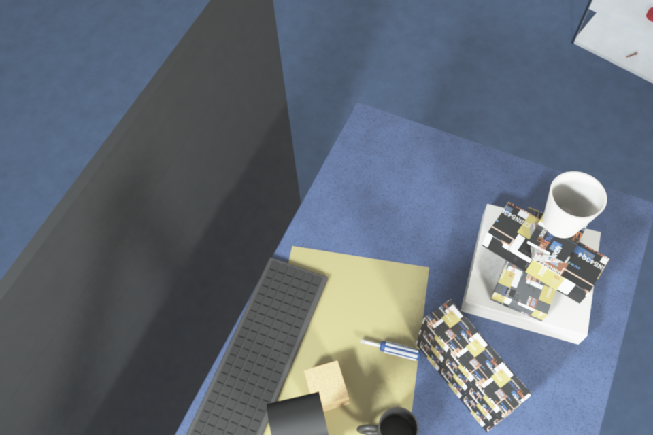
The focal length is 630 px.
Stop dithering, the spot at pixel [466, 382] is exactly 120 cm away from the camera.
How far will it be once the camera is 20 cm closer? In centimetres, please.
That comes to 100 cm.

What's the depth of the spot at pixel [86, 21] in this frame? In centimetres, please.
The range from the camera to the spot at pixel [86, 21] is 308.9 cm.

